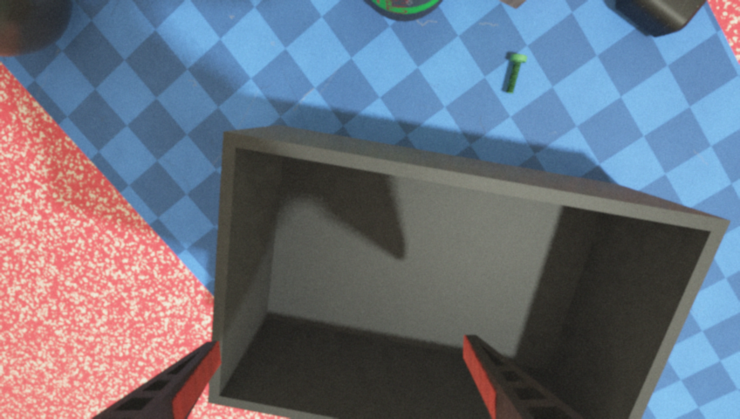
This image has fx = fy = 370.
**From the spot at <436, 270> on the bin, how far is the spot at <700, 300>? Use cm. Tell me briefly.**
It's about 14.9 centimetres.

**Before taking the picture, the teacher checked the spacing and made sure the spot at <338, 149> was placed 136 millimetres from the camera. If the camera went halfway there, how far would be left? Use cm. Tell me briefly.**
That comes to 6.8 centimetres.

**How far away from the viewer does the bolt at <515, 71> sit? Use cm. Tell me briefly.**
17.7 centimetres.

